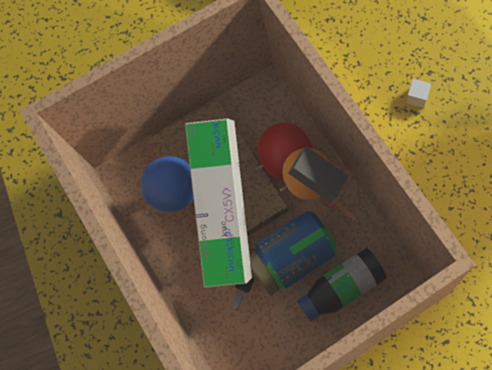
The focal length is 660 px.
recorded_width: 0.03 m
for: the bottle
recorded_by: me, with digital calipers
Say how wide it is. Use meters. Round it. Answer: 0.03 m
